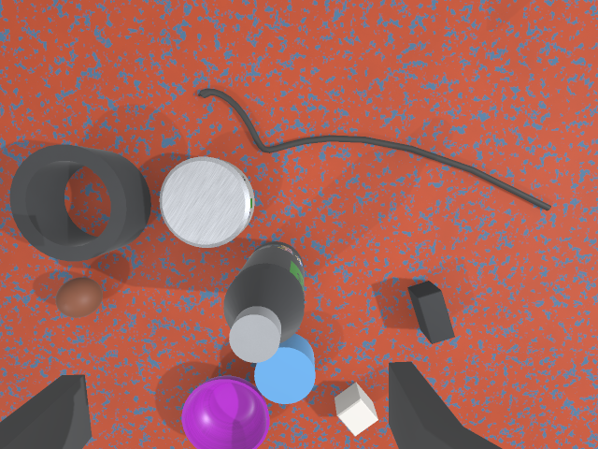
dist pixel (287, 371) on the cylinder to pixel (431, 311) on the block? 0.152 m.
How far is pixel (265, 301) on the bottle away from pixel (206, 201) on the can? 0.131 m.
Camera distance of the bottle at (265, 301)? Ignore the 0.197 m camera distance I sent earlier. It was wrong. 0.212 m.
